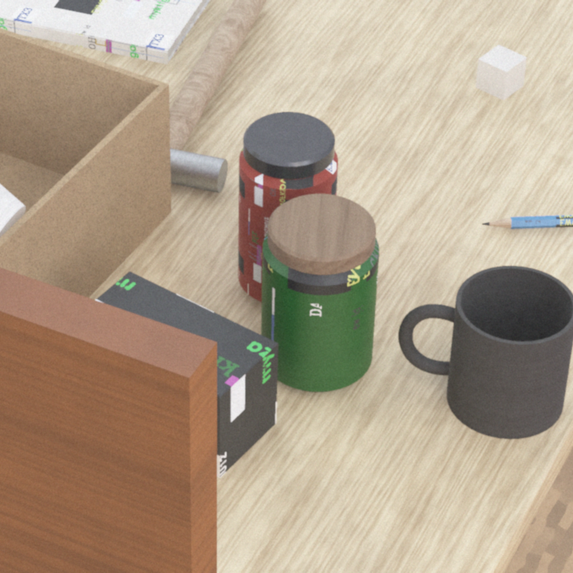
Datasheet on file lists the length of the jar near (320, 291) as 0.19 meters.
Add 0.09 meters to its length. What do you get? 0.28 meters.
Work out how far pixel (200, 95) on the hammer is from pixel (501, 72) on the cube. 0.34 meters.
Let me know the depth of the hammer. 2.3 meters.
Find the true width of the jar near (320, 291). 0.11 meters.
